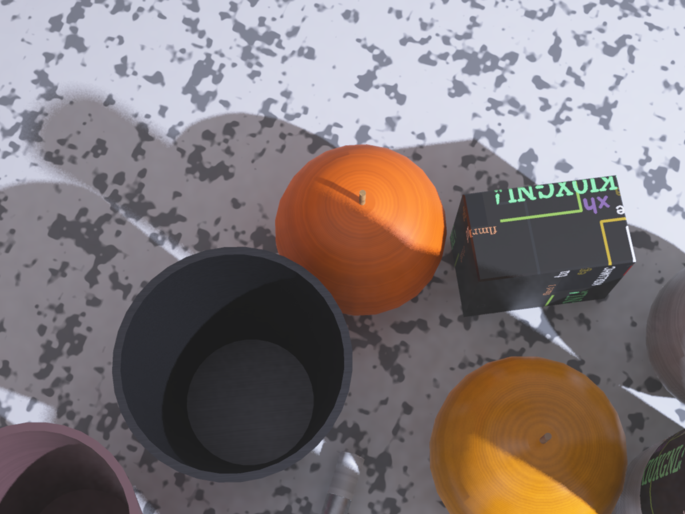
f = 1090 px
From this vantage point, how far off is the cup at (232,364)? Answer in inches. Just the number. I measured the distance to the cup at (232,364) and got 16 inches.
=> 16
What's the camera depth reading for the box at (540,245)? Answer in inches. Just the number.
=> 14.7
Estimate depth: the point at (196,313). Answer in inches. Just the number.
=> 14.8
